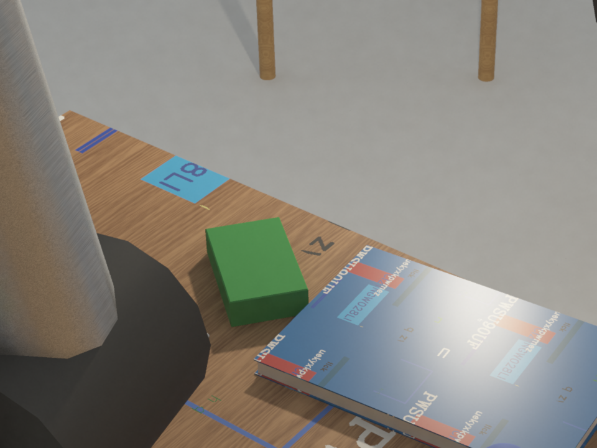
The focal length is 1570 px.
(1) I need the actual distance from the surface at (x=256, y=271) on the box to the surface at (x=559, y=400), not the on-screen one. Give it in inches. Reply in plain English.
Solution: Roughly 9.2 inches in a straight line.
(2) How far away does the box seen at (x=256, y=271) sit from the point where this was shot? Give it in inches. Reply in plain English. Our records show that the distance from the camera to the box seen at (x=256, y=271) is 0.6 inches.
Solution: 0.6 inches can't be right. It looks like about 43.3 inches.
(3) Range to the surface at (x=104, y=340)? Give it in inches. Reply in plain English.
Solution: It's about 28.9 inches away.
